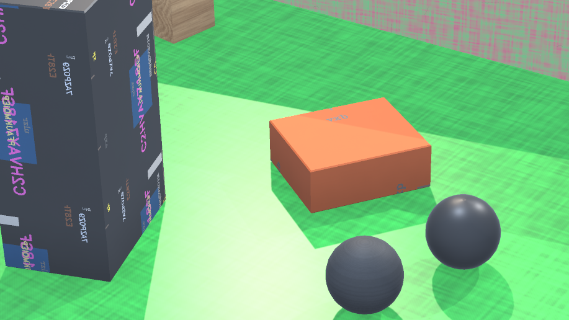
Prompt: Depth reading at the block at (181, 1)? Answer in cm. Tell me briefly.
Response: The scene depth at the block at (181, 1) is 109.5 centimeters.

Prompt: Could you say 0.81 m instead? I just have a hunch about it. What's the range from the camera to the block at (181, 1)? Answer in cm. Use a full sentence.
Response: The z-distance from the camera to the block at (181, 1) is 109.5 centimeters.

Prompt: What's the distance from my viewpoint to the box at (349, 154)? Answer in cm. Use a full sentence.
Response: The box at (349, 154) has a depth from the camera of 89.5 centimeters.

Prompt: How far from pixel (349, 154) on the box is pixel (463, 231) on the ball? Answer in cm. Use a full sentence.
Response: The 3D distance between pixel (463, 231) on the ball and pixel (349, 154) on the box comes to 11 centimeters.

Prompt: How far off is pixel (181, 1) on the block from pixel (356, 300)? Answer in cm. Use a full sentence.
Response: The direct distance between pixel (181, 1) on the block and pixel (356, 300) works out to 38.5 centimeters.

